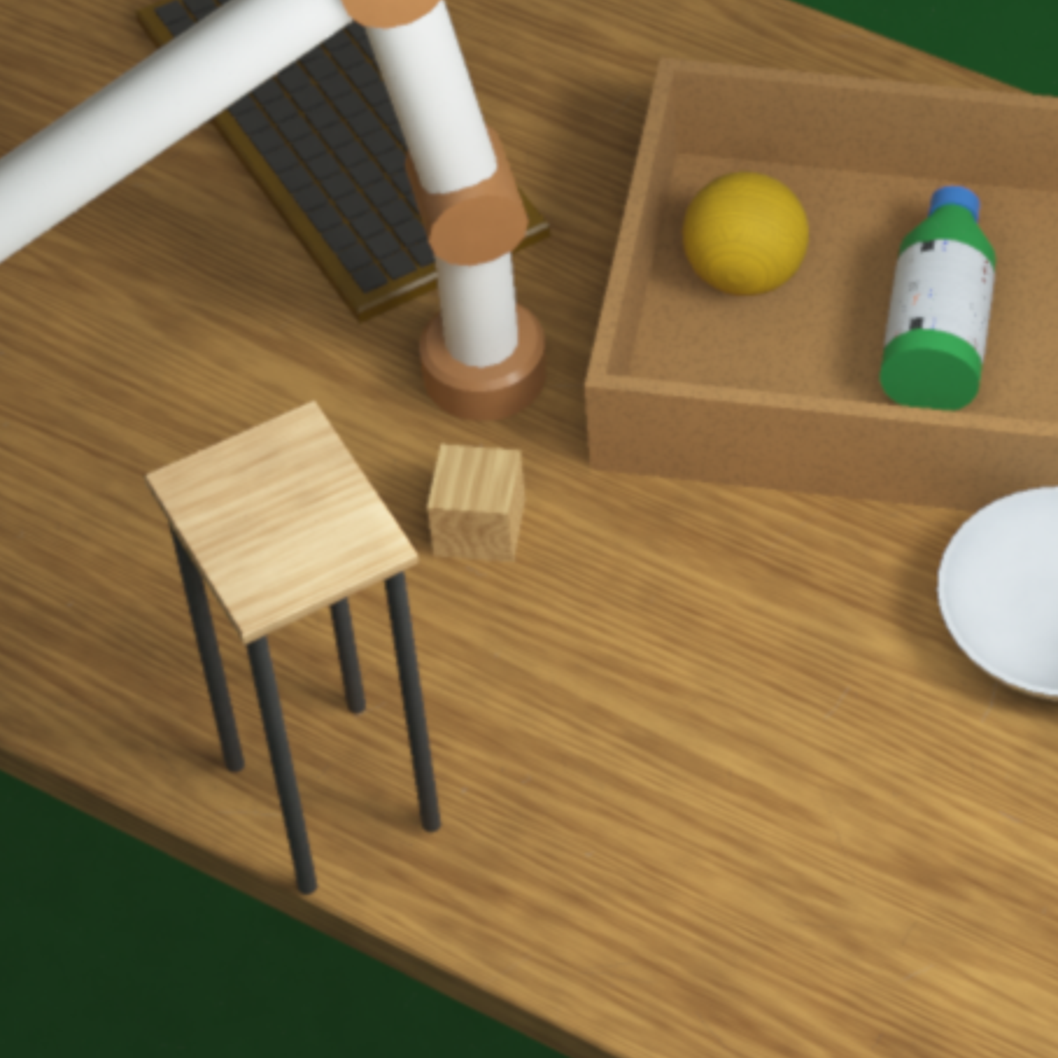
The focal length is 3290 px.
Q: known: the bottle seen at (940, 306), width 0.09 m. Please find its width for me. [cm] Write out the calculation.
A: True size ≈ 9.0 cm (given)
No estimate is needed, so the answer is 9.0 cm.
